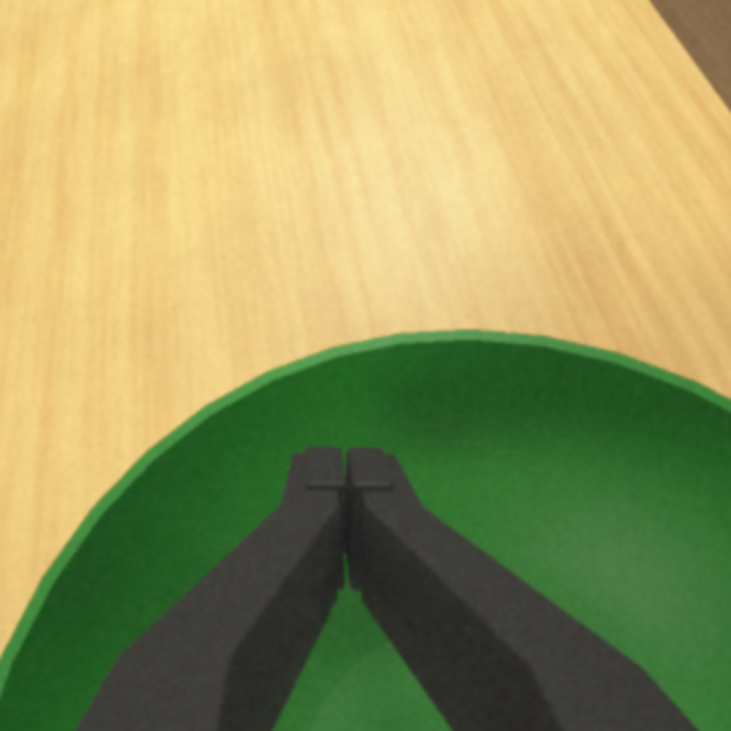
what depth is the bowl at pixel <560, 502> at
19.2 cm
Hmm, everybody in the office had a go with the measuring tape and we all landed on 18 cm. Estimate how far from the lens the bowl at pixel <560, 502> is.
18 cm
